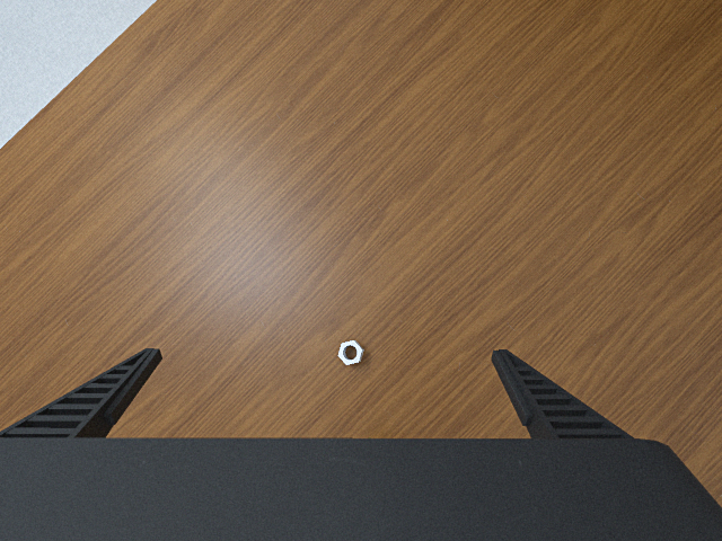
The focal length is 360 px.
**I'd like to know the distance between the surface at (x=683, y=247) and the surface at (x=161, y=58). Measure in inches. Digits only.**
22.9

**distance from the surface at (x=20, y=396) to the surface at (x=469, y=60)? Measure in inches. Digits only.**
22.9

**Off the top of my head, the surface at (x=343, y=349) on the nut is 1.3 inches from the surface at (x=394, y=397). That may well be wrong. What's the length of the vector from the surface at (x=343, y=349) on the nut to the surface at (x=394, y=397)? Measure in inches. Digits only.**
2.3

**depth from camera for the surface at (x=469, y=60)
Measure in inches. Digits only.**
14.3

